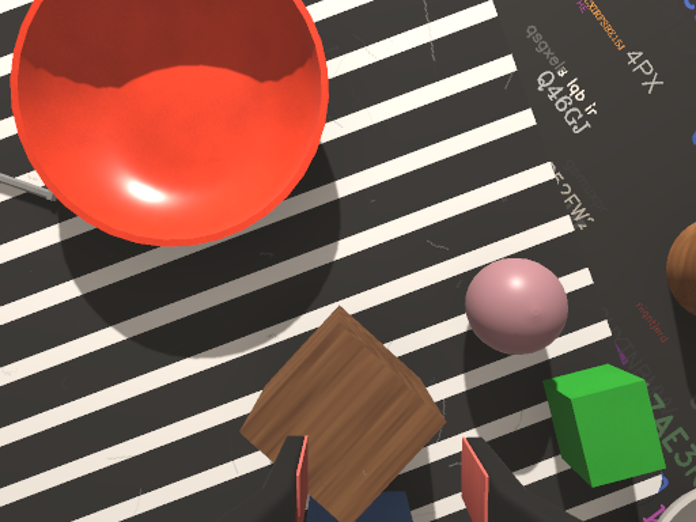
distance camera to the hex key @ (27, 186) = 8.2 inches.
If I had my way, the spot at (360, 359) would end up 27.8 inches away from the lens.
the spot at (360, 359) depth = 6.3 inches.
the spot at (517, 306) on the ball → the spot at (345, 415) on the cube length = 3.1 inches.
